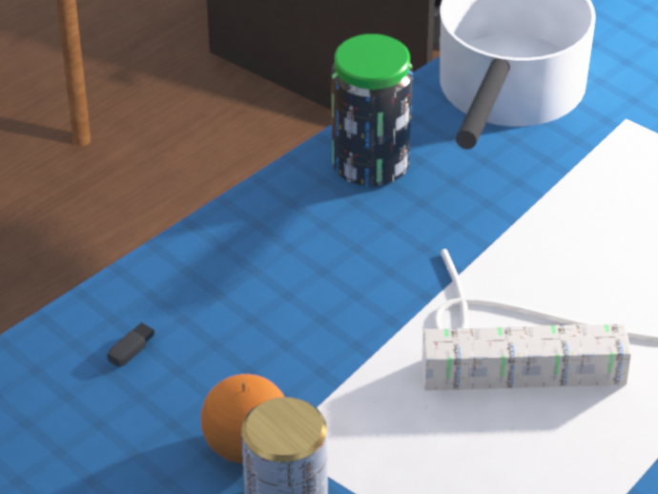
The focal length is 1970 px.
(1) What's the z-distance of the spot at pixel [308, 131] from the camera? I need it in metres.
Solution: about 3.09 m
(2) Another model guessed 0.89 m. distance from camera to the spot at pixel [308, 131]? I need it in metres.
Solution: about 3.09 m
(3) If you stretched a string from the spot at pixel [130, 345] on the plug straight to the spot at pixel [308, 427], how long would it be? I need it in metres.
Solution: about 0.27 m
